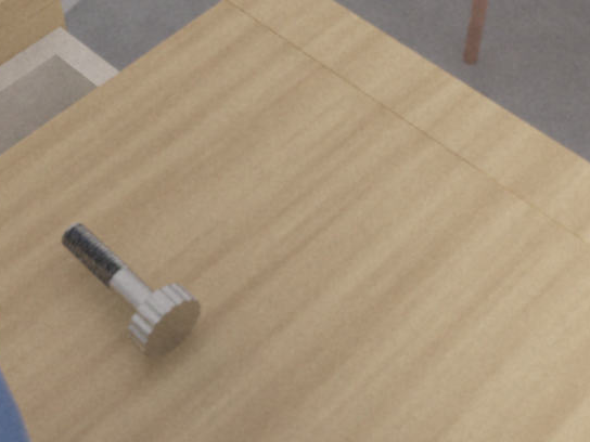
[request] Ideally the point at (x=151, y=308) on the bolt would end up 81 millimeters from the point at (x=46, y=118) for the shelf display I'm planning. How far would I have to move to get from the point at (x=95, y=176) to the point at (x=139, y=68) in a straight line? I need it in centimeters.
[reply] About 3.3 centimetres.
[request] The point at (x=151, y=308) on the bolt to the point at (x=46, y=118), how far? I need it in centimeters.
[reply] It's about 14.6 centimetres.
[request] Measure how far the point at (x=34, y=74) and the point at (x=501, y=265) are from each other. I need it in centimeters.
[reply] Estimated: 15.6 centimetres.
